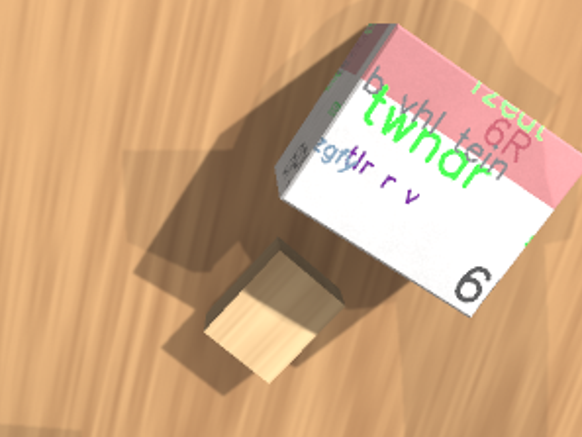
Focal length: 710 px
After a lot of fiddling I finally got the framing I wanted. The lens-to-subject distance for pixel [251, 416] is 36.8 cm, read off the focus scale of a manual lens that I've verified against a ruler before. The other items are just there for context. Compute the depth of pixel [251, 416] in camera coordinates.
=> 36.8 cm
